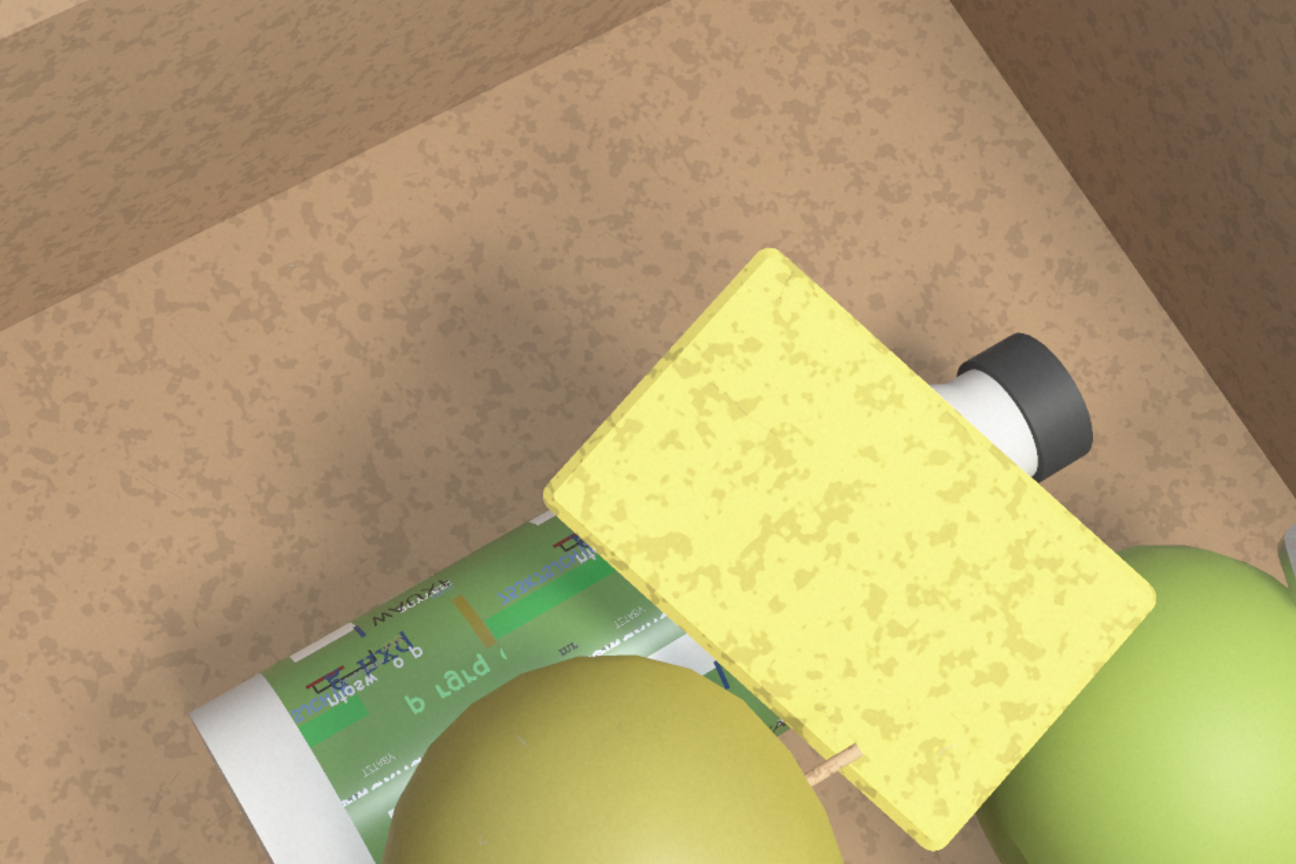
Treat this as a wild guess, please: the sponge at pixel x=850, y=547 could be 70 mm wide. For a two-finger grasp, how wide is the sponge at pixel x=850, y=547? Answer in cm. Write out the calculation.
Depth ≈ 37.9 cm
Endpoints: (736, 676), (967, 420)
Apparent size = √((967 − 736)² + (676 − 420)²) = 345 px
Focal length ≈ 2180 px
Real size = depth × apparent size / focal length = 37.9 × 345 / 2180 = 6.0 cm
